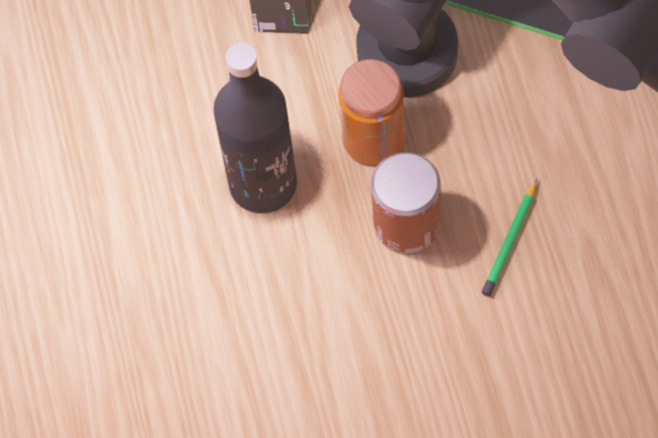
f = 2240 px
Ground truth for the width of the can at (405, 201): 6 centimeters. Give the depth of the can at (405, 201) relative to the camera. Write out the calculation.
Physical size: about 6.0 cm (your figure)
Edges: (372, 202), (440, 202)
Size in pixels = 440 - 372 = 68 px
Distance = focal length * physical size / size in pixels = 2240 * 6.0 / 68 = 197.6 cm
